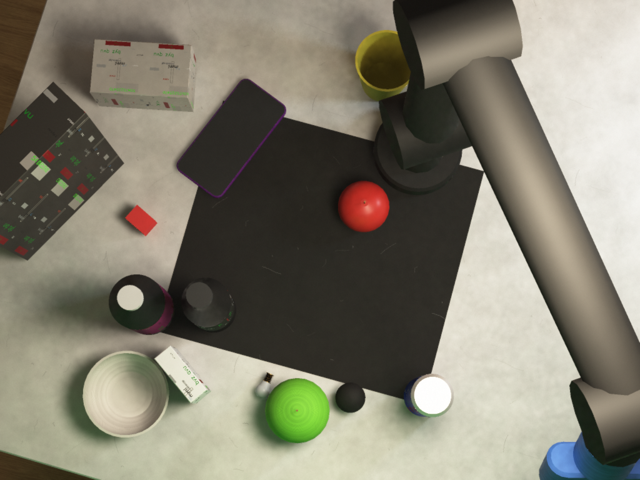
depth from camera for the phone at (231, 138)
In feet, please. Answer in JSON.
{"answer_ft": 5.8}
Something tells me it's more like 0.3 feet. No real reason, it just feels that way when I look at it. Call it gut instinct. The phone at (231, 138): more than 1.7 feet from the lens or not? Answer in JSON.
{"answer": true}
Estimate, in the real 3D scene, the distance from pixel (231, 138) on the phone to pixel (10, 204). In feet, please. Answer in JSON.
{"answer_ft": 1.2}
